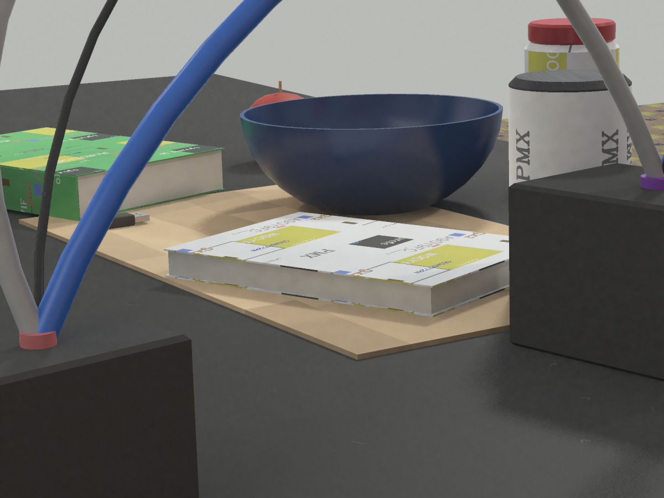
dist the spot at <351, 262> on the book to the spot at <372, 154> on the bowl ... 18cm
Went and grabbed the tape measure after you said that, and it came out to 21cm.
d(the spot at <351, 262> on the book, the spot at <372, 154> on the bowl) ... 21cm
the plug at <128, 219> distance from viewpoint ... 141.3cm
